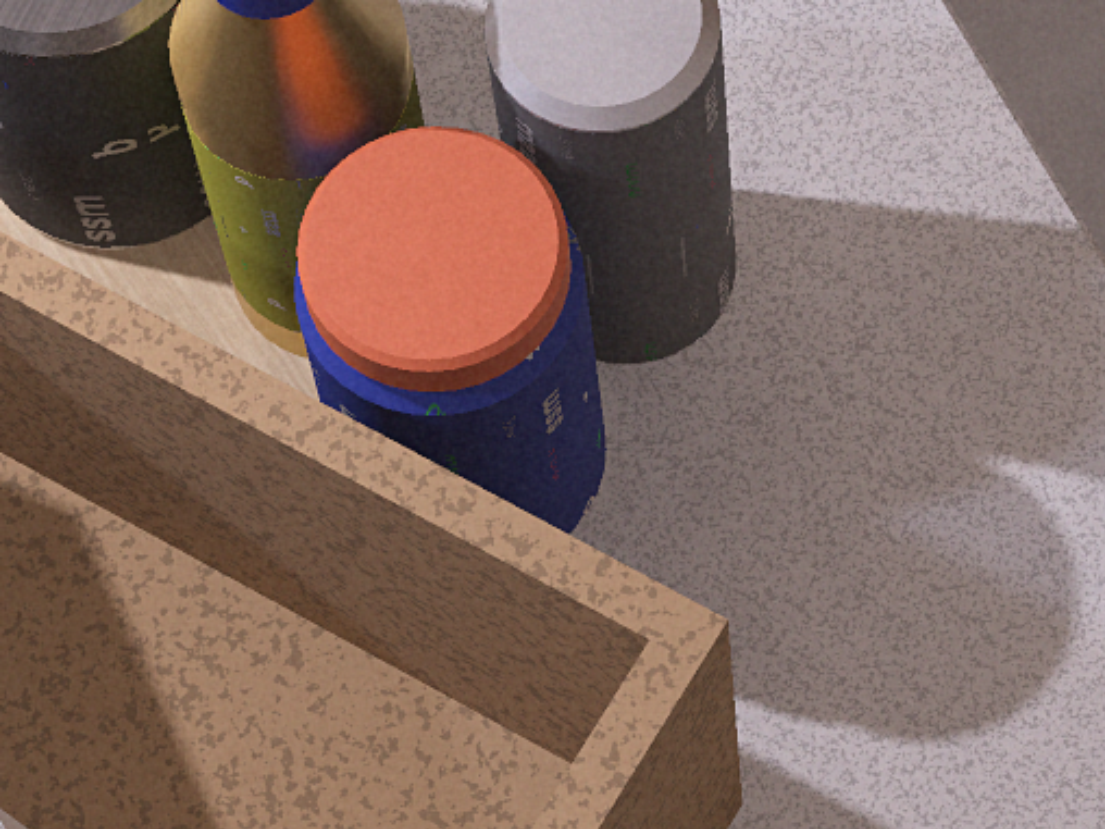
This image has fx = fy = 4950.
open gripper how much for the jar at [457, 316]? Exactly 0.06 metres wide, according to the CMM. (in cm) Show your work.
Actual span ≈ 6.0 cm (your figure)
No estimate is needed, so the answer is 6.0 cm.
